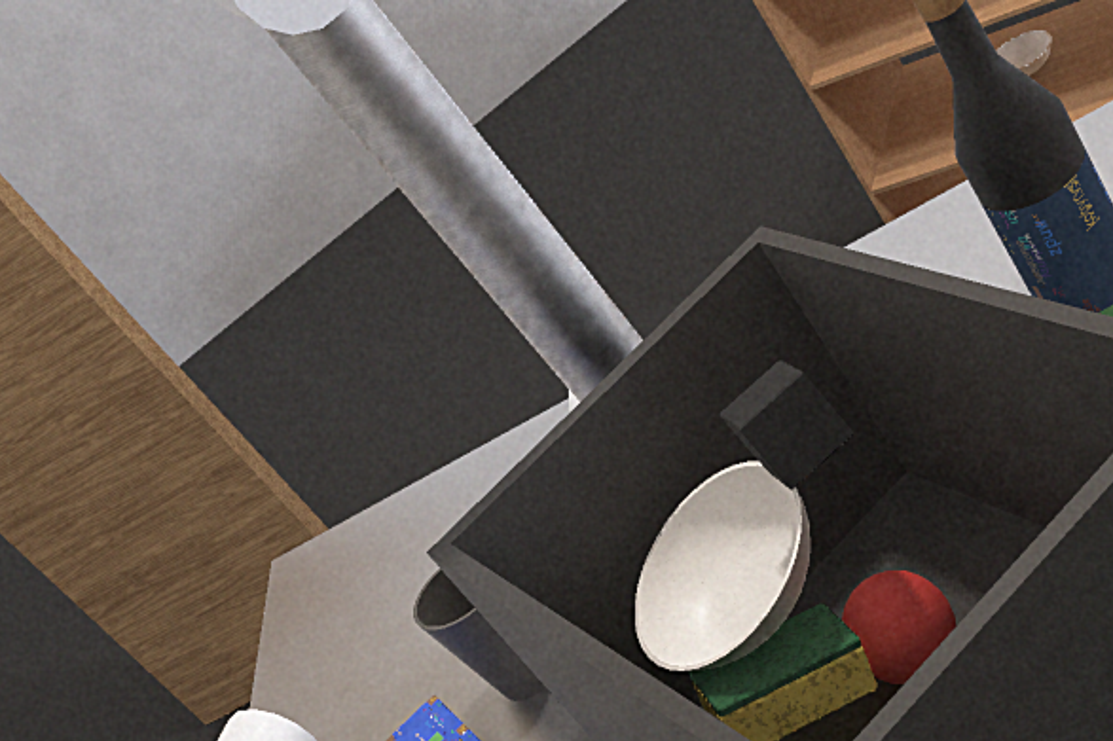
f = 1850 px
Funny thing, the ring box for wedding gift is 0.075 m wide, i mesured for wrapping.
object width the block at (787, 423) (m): 0.053
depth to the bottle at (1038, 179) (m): 1.173
